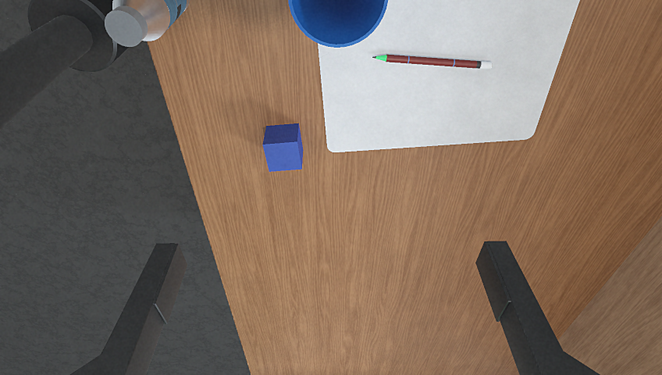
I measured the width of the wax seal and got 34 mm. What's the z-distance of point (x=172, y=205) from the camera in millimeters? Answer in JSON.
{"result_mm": 1532}
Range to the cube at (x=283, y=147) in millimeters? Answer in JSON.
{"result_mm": 490}
